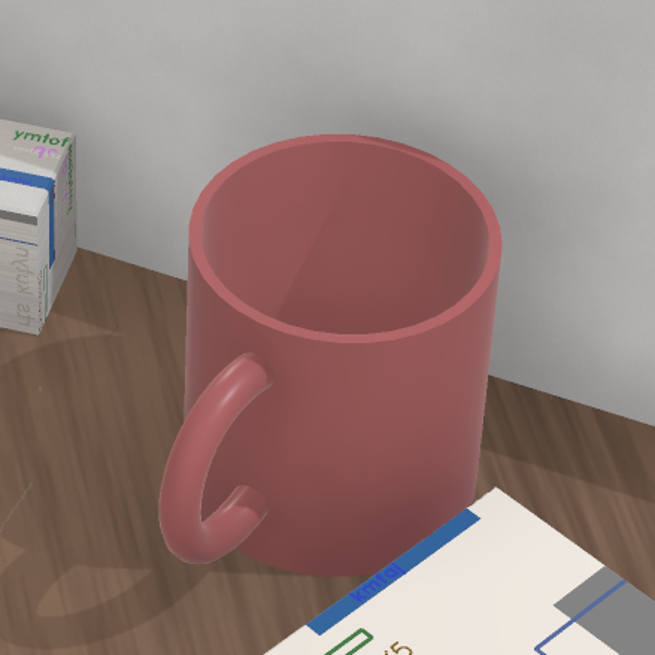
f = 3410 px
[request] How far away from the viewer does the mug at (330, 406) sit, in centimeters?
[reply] ~81.2 centimeters
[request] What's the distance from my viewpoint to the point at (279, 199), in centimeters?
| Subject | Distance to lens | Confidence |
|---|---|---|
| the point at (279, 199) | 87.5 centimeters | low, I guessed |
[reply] ~85.8 centimeters
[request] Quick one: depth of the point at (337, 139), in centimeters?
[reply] ~85.1 centimeters
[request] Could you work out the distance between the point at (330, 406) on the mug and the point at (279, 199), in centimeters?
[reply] ~7 centimeters
